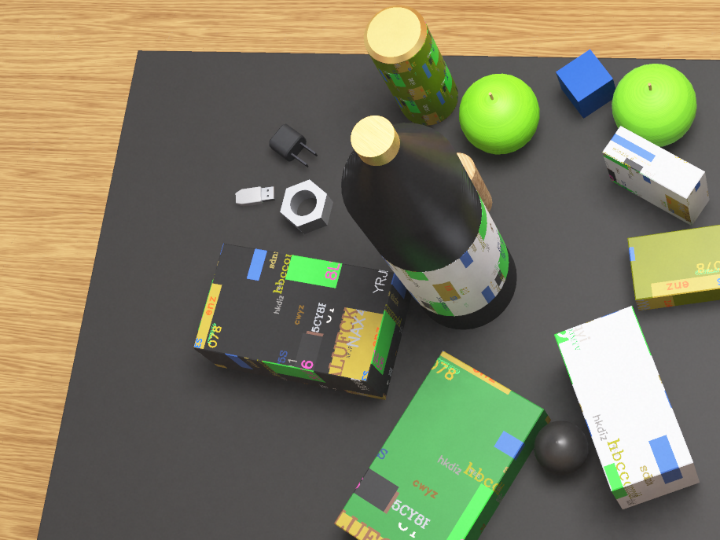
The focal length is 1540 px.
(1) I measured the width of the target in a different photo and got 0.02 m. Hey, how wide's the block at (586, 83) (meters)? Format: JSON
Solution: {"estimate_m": 0.04}
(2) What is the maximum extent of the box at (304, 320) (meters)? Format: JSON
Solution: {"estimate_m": 0.17}
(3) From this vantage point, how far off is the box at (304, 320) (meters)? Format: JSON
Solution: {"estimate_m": 1.27}
